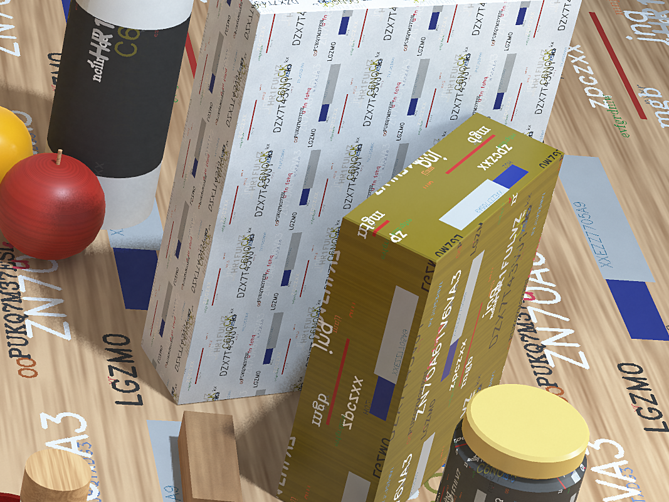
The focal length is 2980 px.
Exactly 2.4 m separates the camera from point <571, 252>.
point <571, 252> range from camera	2.4 m.
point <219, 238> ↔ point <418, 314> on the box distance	0.2 m.
